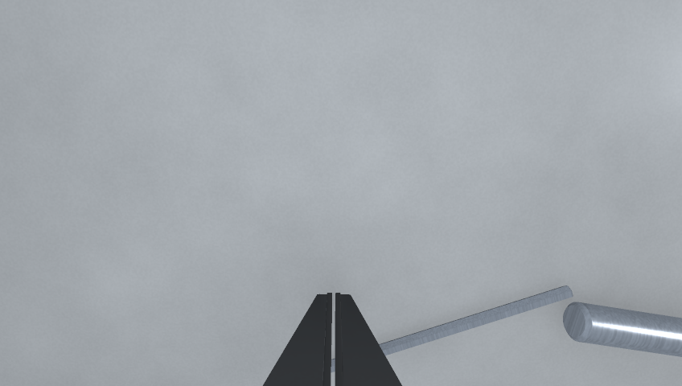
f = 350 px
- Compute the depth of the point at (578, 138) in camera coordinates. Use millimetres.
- ~108 mm
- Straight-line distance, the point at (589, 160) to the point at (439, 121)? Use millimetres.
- ~49 mm
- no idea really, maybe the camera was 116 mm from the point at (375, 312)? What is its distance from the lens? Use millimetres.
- ~118 mm
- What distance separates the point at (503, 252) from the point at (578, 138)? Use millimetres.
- ~42 mm
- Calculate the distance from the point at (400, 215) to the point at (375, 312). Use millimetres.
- ~35 mm
